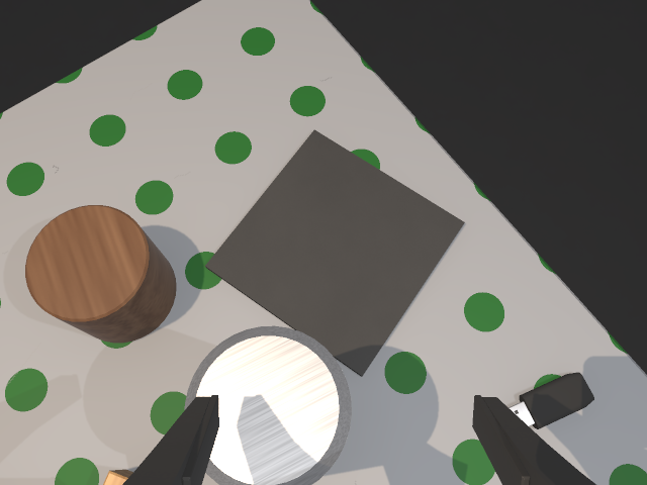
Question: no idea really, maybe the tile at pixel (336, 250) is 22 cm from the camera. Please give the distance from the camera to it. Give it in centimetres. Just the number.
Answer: 34

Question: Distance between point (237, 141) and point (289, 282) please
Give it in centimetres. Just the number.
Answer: 9.7

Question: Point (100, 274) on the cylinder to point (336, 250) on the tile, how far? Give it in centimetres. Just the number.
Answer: 12.7

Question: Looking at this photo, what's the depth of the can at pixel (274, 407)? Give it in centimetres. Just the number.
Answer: 18.6

